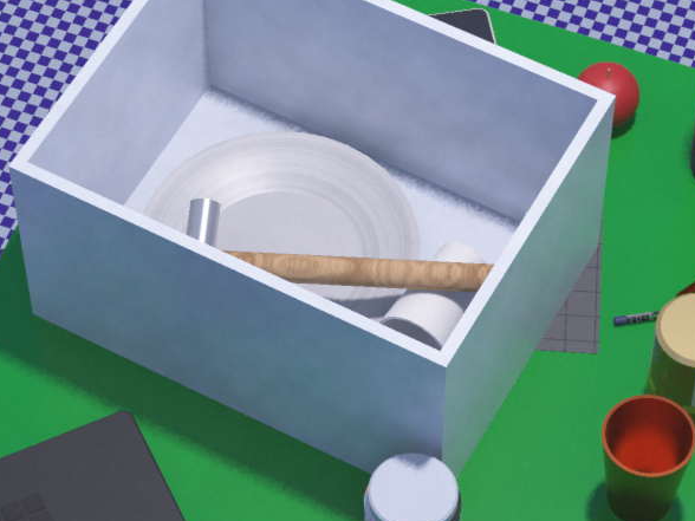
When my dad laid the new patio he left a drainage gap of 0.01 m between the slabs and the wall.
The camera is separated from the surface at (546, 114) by 2.52 m.
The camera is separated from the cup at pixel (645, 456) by 2.5 m.
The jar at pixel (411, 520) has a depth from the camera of 2.39 m.
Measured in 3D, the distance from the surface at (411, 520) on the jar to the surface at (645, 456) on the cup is 0.23 m.
